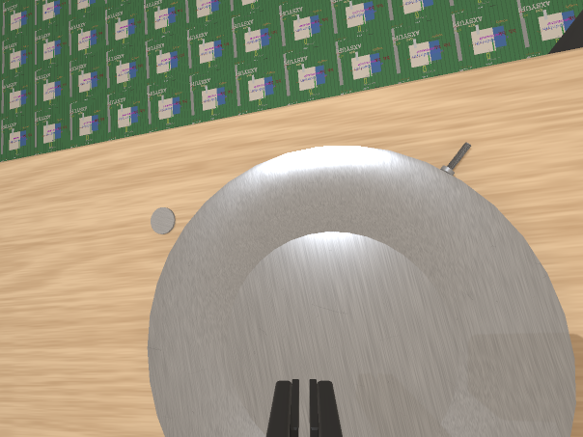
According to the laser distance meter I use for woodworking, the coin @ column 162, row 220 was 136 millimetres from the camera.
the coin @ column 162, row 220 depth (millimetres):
136
